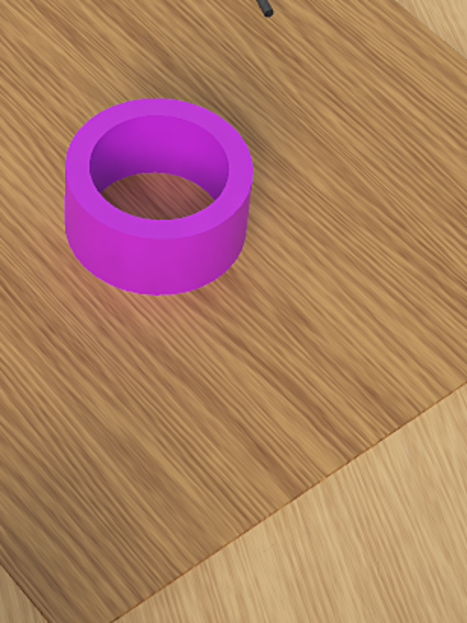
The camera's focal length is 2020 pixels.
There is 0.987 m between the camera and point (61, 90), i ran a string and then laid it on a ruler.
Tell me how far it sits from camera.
0.987 m

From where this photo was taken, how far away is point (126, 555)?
0.831 m

